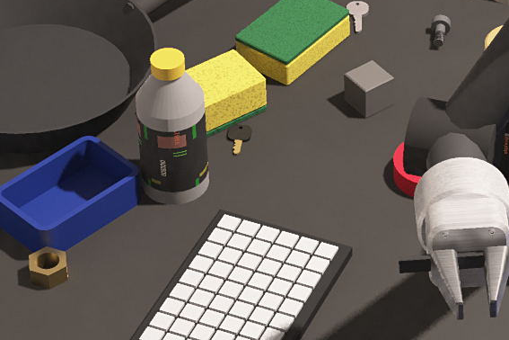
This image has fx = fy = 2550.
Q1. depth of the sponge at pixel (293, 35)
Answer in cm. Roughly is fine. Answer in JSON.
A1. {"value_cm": 247}

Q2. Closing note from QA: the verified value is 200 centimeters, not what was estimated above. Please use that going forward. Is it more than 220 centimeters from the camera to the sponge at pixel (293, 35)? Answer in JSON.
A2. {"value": false}

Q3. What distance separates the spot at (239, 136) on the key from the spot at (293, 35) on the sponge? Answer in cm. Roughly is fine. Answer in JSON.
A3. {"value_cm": 10}

